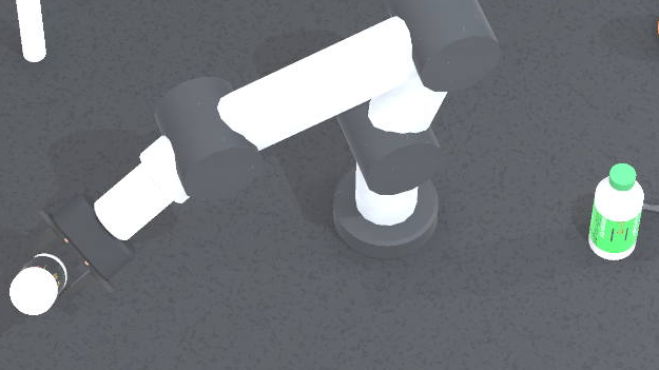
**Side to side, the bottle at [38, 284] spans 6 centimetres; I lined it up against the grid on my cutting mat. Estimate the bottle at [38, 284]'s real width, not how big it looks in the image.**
6 centimetres.

